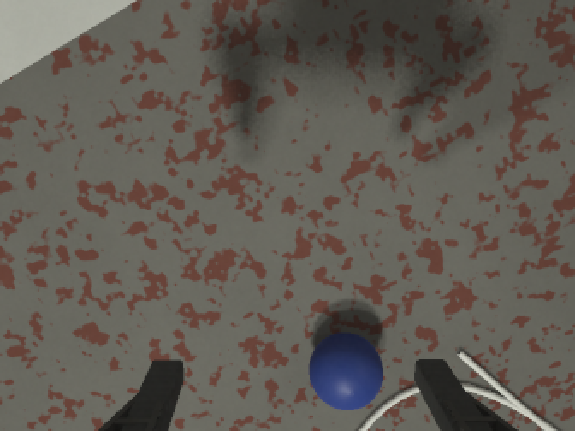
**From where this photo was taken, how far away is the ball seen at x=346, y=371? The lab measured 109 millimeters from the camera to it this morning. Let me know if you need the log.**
That's 109 millimeters.

